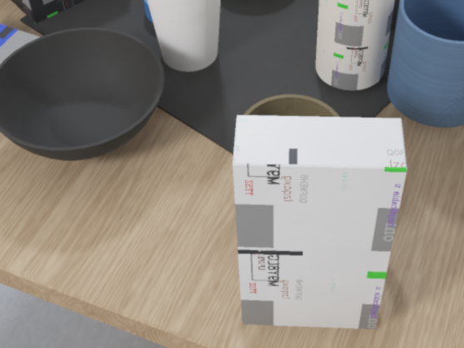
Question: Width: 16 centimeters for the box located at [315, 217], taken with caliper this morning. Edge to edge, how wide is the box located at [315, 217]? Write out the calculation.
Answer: Actual span ≈ 16.0 cm (given)
There's nothing to calculate: the width is 16.0 cm.
